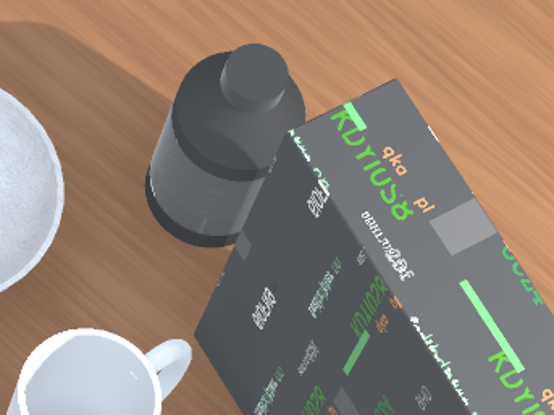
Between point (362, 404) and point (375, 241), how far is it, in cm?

10

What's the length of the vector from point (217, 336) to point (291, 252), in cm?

14

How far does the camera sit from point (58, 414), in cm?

176

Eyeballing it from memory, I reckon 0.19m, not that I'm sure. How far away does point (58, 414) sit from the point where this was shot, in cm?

176

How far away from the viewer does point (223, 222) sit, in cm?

180

